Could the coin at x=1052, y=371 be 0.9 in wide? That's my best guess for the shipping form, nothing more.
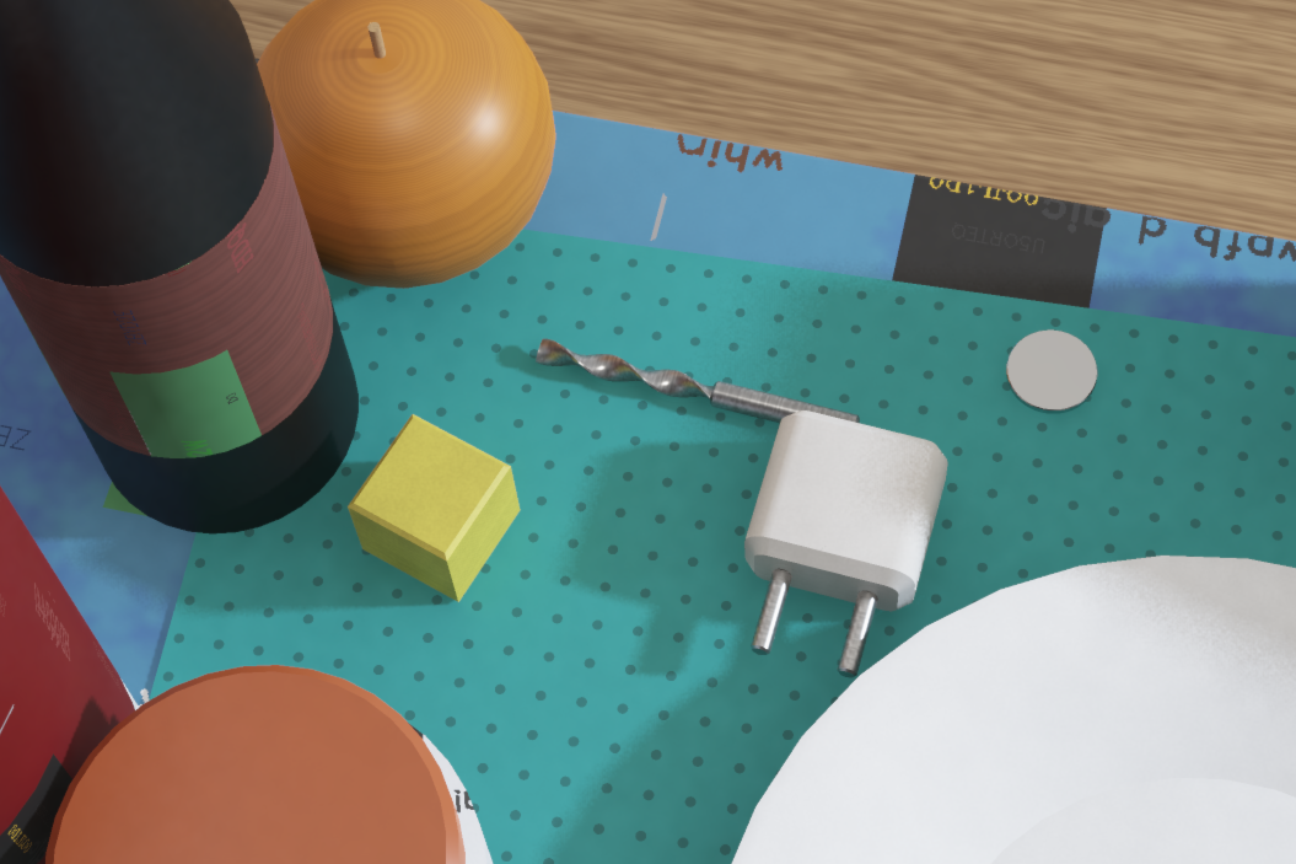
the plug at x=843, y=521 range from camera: 22.5 in.
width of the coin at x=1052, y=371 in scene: 0.8 in.
